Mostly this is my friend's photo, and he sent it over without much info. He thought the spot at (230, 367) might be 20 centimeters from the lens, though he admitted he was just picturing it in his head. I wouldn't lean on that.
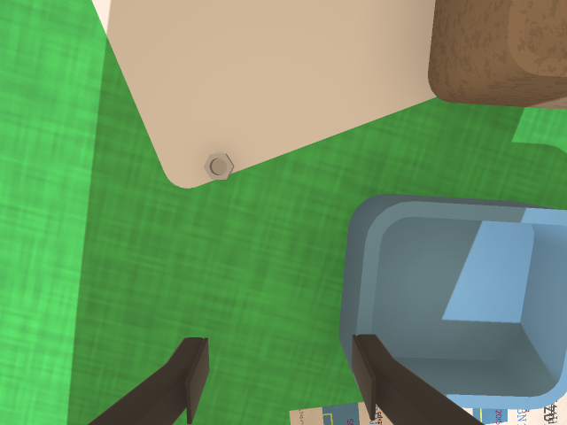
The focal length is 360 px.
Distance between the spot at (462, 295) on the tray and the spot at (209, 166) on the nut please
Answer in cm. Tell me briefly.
Straight line: 15.4 centimeters.

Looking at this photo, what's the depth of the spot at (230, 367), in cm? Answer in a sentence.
The depth is 20.3 centimeters.

